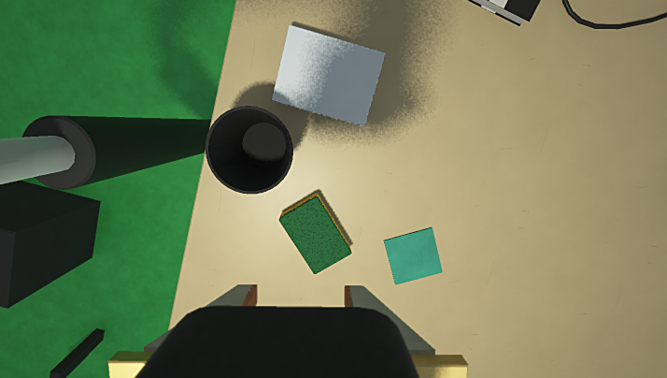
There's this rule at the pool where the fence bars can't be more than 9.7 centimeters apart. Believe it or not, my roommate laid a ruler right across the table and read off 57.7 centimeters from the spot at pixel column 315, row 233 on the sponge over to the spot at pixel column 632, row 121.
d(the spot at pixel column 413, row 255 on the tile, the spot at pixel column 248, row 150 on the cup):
35.1 centimeters
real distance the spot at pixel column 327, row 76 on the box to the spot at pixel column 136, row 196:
165.8 centimeters
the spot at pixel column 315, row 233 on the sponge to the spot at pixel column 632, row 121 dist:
57.7 centimeters
